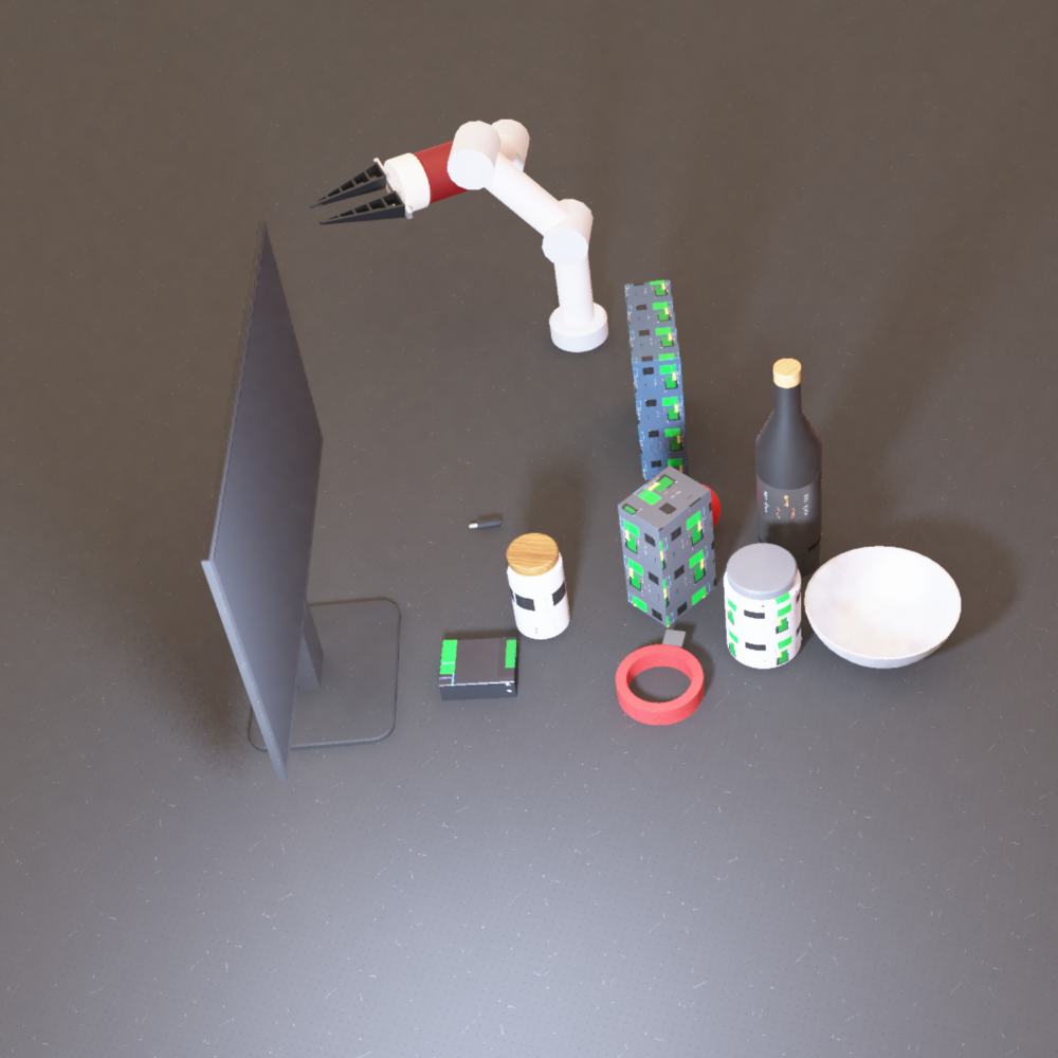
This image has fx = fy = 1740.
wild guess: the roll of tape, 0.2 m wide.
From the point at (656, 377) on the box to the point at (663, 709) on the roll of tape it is 0.4 m.
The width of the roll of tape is 0.1 m.
